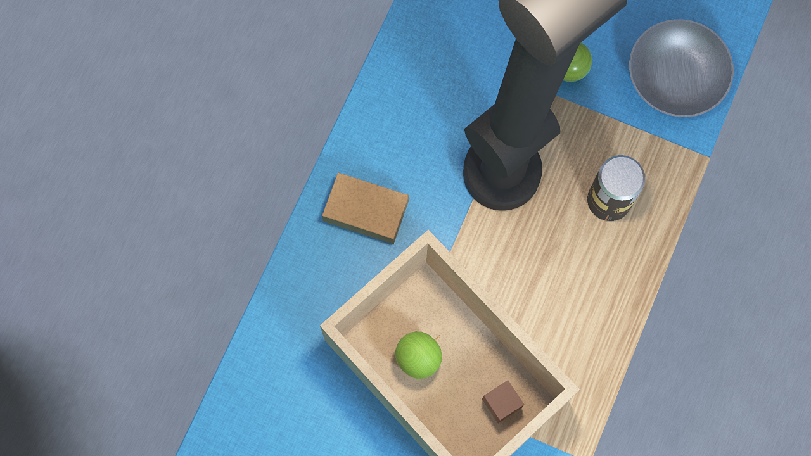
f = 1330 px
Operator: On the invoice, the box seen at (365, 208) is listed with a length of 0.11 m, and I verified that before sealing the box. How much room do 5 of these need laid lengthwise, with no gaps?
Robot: 0.55 m
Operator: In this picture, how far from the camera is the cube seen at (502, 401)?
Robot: 1.83 m
